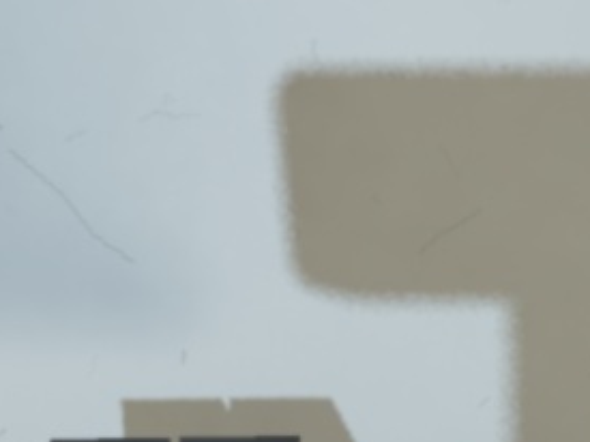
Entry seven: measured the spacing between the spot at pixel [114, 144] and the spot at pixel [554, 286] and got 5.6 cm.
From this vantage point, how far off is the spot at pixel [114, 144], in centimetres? ~11.9 cm.
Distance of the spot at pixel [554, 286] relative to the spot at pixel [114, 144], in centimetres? 5.6 cm.
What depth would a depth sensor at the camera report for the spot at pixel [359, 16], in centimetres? ~11.2 cm.
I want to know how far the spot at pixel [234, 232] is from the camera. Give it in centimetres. ~12.6 cm.
